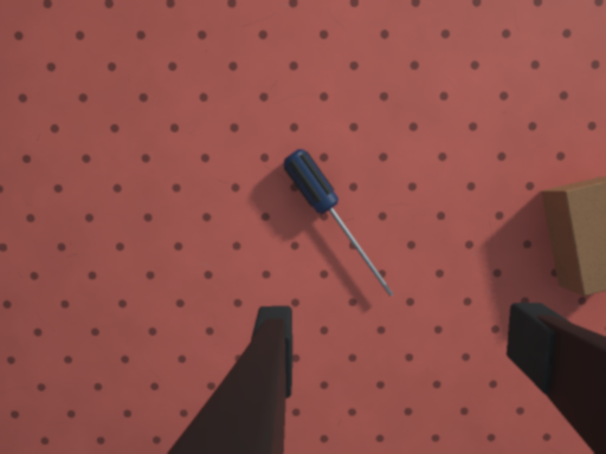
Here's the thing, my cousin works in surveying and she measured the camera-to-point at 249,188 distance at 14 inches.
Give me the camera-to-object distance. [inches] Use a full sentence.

The range from the camera to the point at 249,188 is 14 inches.

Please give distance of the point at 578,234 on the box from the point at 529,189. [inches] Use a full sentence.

Taking depth into account, the point at 578,234 on the box and the point at 529,189 are 2 inches apart.

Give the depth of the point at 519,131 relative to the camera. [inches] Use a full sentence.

Along the camera's viewing axis, the point at 519,131 is 13.9 inches out.

